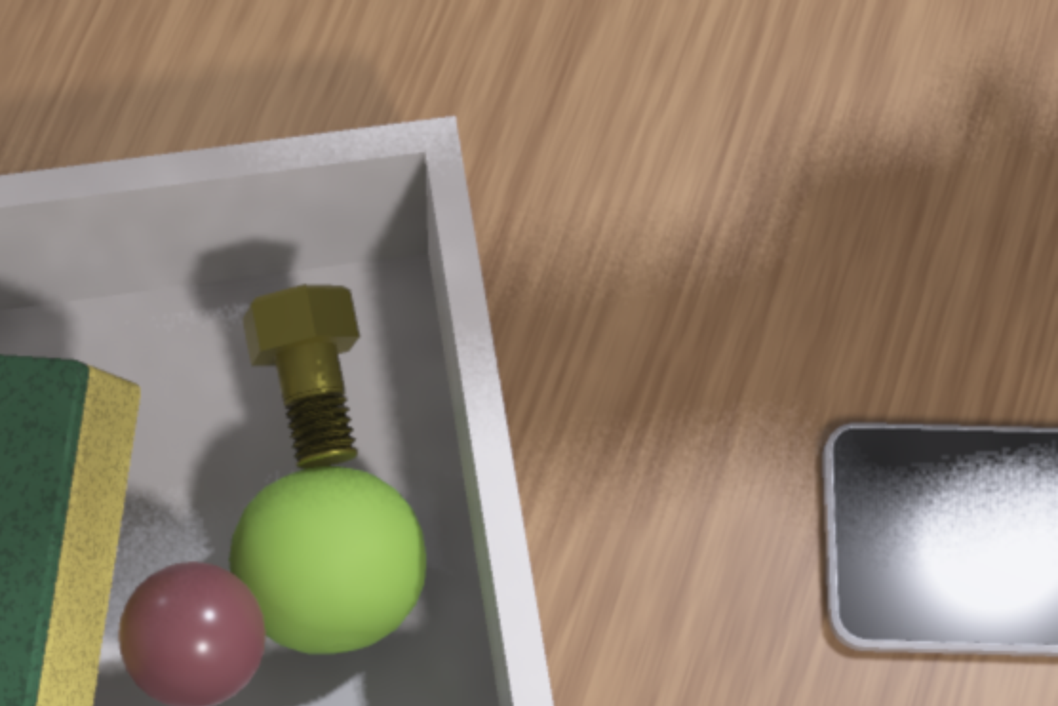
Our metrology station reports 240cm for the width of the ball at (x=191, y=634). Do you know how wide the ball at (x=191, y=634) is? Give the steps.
240cm can't be right, so I'll go by the picture.
Distance from the camera ≈ 57.3 cm
Edges: (126, 668), (257, 602)
Size in the image = sqrt((257 - 126)^2 + (668 - 602)^2) = 147 px
Focal length ≈ 1990 px
Real size = distance from the camera * size in the image / focal length = 57.3 * 147 / 1990 = 4.2 cm
